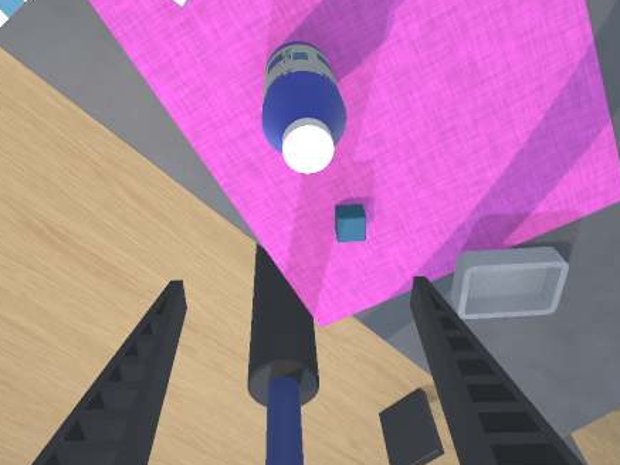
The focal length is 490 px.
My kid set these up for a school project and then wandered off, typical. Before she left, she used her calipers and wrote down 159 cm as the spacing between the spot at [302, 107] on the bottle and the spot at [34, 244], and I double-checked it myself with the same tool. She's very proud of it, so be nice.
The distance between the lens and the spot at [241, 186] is 48 cm.
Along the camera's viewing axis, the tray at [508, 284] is 57 cm out.
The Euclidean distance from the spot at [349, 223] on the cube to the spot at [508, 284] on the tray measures 22 cm.
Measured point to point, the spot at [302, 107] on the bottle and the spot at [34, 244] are 159 cm apart.
